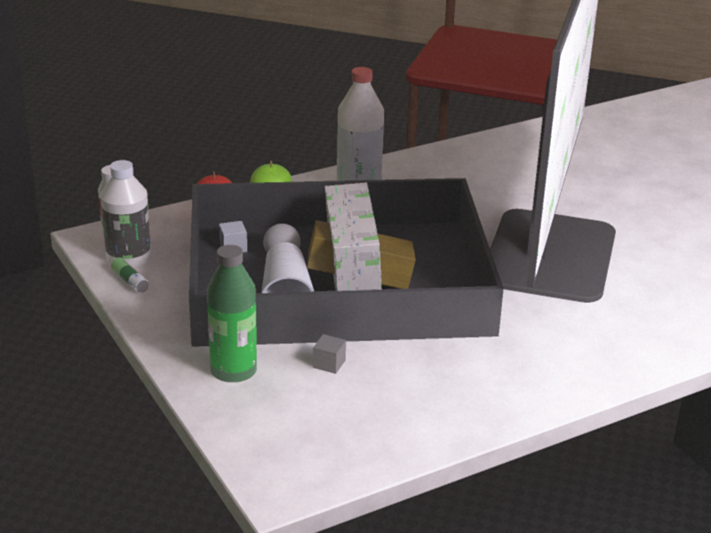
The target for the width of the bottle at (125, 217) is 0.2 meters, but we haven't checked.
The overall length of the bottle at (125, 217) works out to 0.15 meters.
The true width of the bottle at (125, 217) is 0.06 meters.
